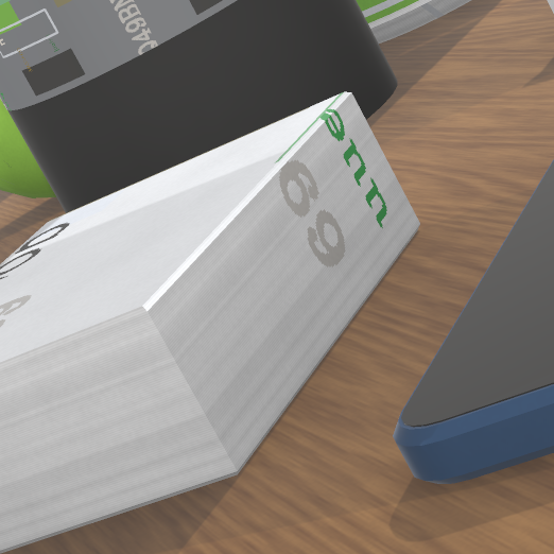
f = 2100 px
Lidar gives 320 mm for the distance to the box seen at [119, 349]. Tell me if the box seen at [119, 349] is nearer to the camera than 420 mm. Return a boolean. true
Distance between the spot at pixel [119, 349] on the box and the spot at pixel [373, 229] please Straight line: 81 mm.
